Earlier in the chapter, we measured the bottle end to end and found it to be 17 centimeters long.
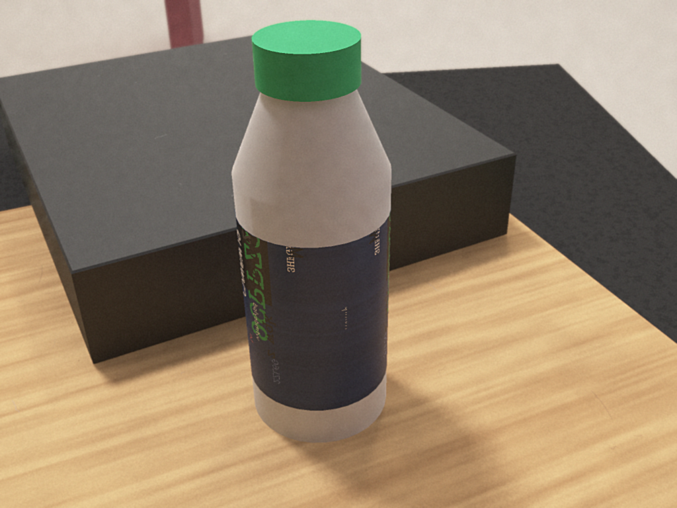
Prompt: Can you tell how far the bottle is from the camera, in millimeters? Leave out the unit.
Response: 273

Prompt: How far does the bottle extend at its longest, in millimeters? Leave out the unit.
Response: 170

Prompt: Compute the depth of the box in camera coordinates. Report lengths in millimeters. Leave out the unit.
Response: 407

